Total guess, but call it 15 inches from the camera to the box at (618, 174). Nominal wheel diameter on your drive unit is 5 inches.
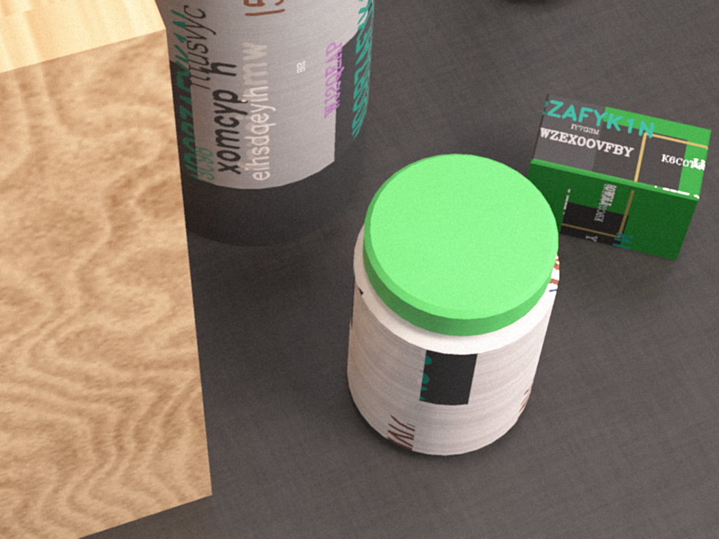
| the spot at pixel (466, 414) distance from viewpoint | 23 inches |
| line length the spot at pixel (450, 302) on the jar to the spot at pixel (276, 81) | 4 inches |
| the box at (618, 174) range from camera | 25 inches |
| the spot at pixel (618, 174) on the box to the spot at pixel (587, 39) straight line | 4 inches |
